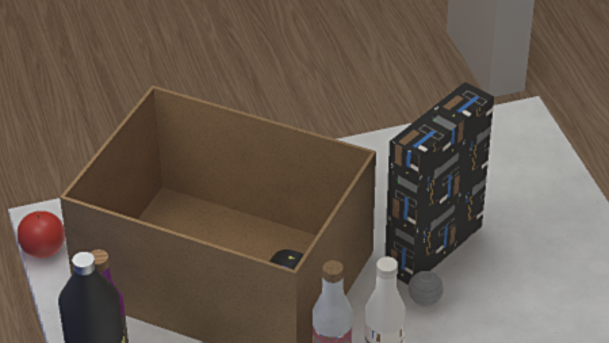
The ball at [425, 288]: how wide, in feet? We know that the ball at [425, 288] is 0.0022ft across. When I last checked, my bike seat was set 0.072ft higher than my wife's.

I think there's been a mix-up: it looks like 0.2ft, not 0.0022ft.

